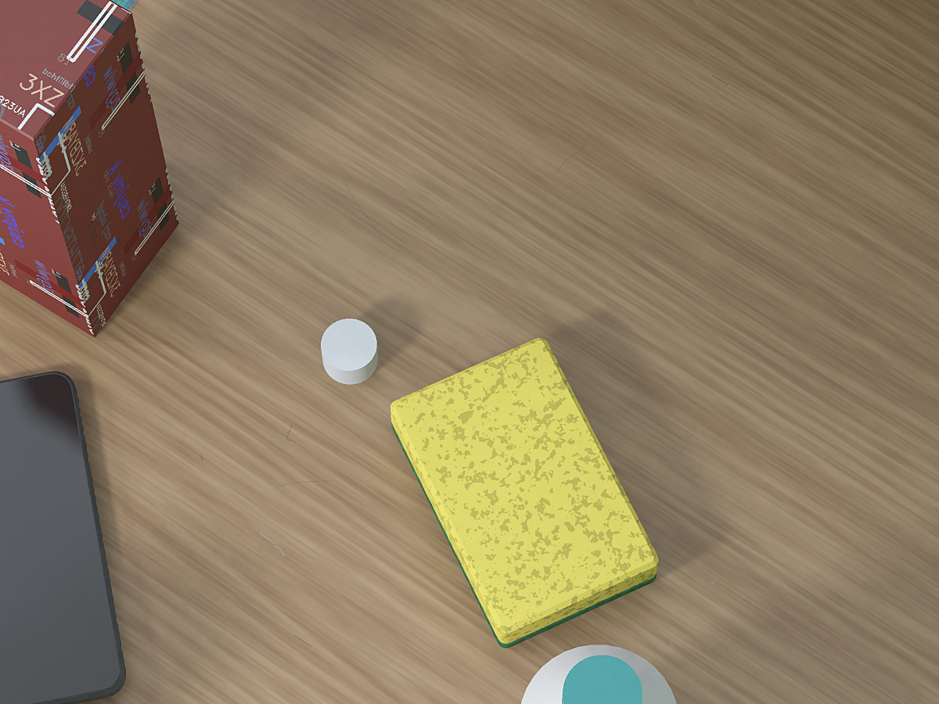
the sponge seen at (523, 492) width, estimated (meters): 0.08
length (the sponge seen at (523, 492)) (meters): 0.12
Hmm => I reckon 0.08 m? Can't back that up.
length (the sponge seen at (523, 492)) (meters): 0.12
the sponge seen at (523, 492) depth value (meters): 1.36
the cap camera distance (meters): 1.39
